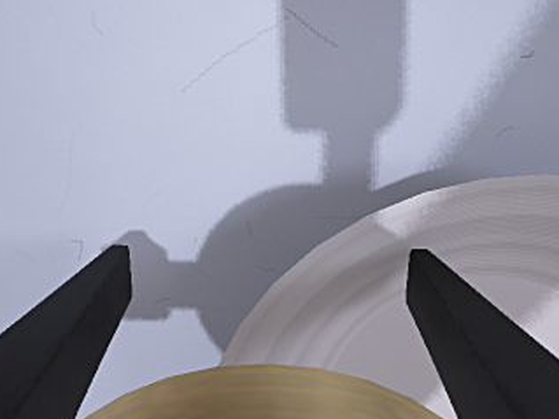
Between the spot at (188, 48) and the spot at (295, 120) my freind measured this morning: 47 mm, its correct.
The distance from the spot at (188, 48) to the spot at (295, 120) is 47 mm.
